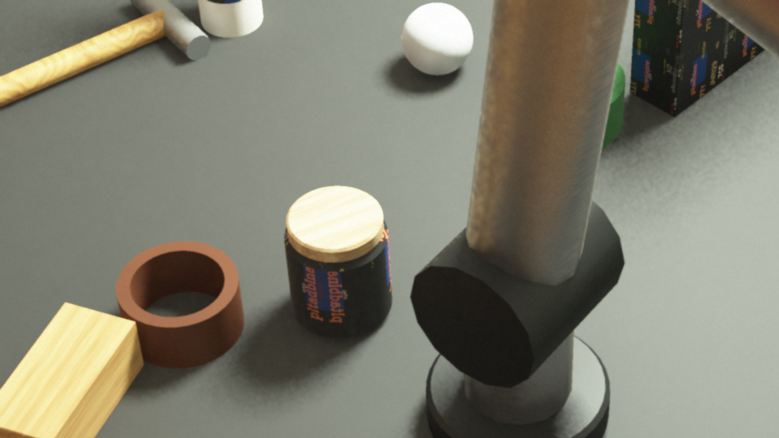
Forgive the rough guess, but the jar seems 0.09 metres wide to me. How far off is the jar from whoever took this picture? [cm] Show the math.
Actual size ≈ 8.1 cm
Edges: (287, 265), (388, 258)
Size in pixels = √((388 − 287)² + (265 − 258)²) = 101 px
Focal length ≈ 1900 px
Distance from the camera = focal length × actual size / size in pixels = 1900 × 8.1 / 101 = 152.4 cm
